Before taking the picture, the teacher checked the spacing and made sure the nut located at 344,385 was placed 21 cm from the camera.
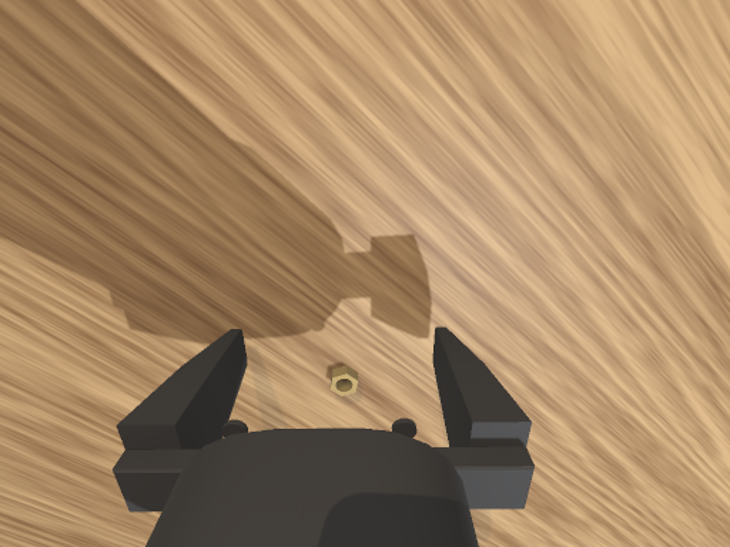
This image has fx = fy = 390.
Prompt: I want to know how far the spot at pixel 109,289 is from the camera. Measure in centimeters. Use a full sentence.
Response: The depth of the spot at pixel 109,289 is 18.1 cm.

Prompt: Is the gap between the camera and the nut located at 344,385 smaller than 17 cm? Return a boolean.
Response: False

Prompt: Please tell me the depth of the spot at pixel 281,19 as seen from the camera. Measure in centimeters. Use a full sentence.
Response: Relative to the camera, the spot at pixel 281,19 sits at a depth of 13.8 cm.

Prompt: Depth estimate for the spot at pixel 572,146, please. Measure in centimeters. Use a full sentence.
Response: The distance from the camera to the spot at pixel 572,146 is 16.3 cm.

